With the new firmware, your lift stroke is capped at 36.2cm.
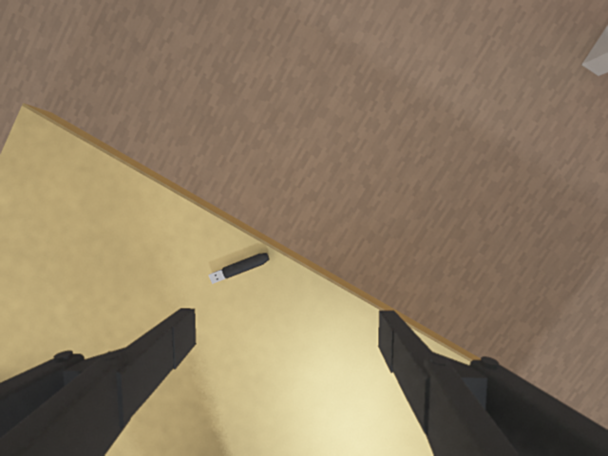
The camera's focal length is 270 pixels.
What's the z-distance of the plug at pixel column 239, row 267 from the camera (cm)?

around 21.8cm

